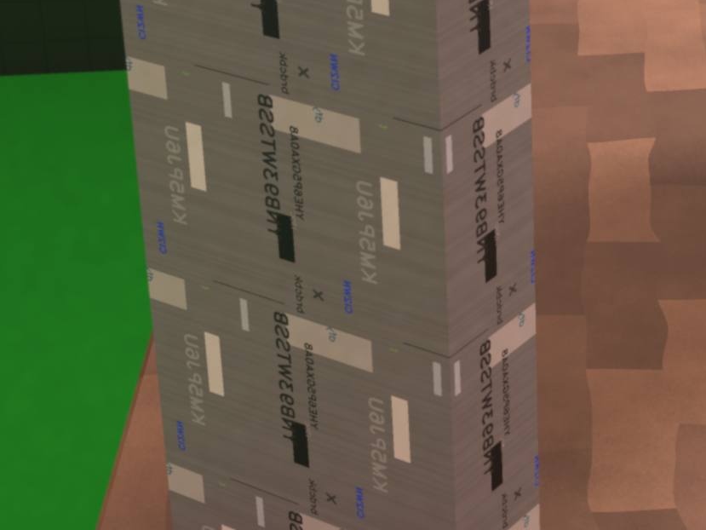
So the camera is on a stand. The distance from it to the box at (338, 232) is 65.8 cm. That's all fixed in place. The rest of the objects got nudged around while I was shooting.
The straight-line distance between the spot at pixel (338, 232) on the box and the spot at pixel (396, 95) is 4.9 cm.
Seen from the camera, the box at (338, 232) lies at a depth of 65.8 cm.
